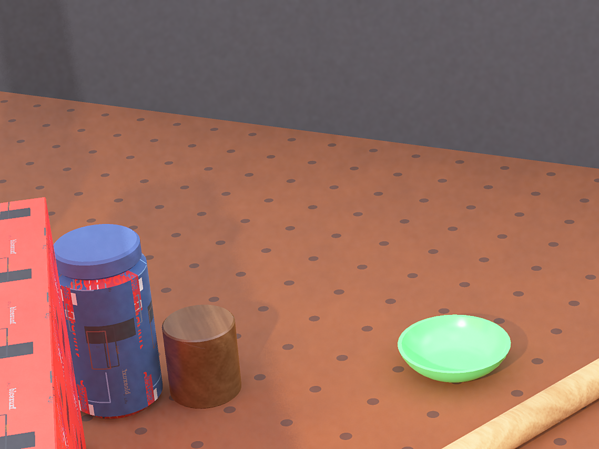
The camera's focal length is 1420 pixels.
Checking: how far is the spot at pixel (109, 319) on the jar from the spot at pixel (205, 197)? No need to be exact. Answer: 16 in
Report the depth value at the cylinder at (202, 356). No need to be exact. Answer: 41 in
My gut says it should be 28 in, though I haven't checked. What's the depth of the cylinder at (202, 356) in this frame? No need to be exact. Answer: 41 in
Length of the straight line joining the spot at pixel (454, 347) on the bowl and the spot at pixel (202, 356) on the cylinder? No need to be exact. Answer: 8 in
